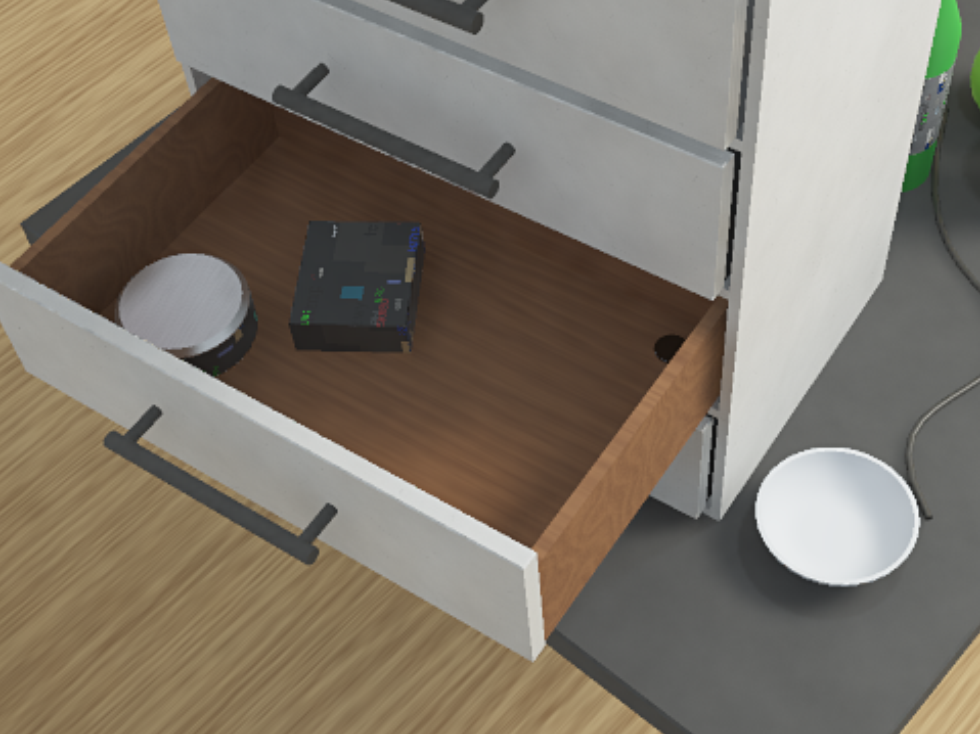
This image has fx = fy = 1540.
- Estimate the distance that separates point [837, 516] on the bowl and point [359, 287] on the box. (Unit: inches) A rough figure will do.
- 14 inches.
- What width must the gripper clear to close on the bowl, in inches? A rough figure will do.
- 4 inches.
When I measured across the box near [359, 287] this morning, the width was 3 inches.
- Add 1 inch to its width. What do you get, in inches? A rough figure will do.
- 4 inches.
